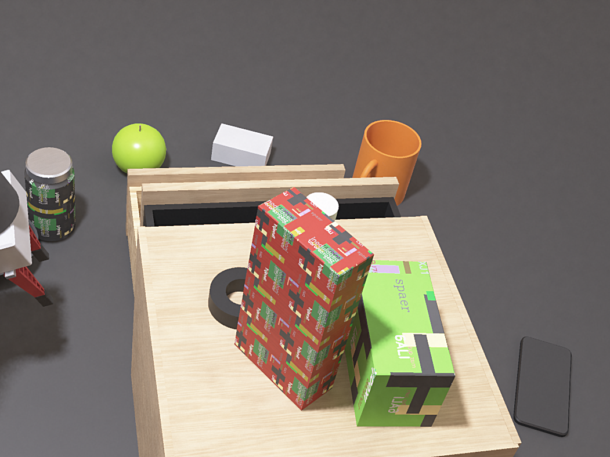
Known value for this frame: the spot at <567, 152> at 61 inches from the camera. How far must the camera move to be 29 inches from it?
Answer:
32 inches
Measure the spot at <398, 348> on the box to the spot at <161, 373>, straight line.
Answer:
8 inches
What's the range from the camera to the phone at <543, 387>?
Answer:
46 inches
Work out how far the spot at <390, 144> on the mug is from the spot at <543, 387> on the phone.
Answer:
17 inches
